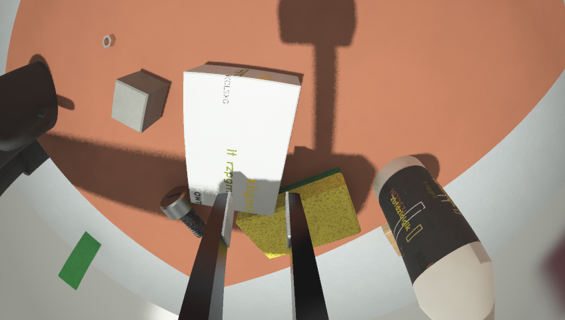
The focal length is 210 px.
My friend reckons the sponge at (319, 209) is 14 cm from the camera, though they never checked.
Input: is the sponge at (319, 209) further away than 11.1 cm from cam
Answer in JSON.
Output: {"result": true}
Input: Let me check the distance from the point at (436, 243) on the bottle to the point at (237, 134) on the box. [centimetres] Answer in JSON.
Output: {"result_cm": 12.8}
